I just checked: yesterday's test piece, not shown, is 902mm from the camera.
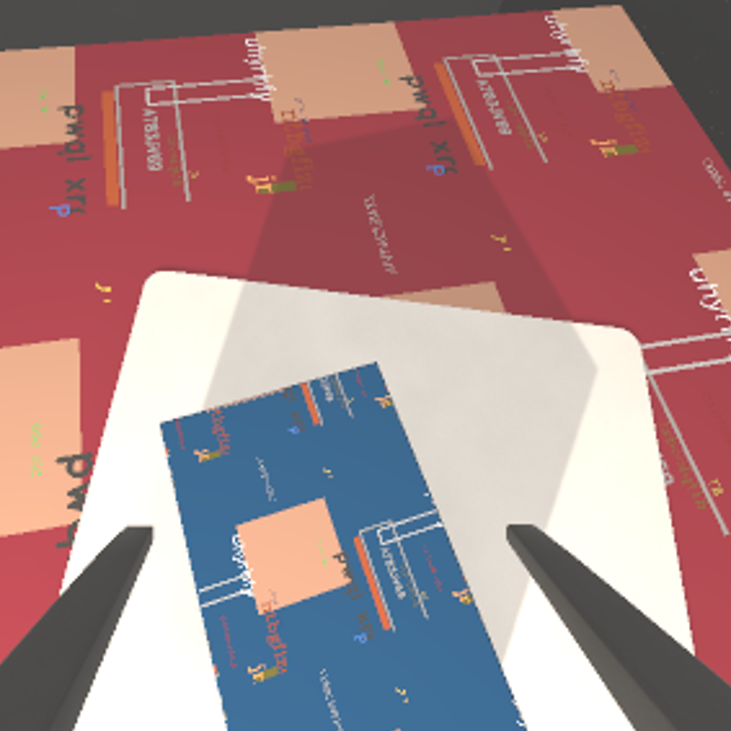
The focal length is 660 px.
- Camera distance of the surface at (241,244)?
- about 338mm
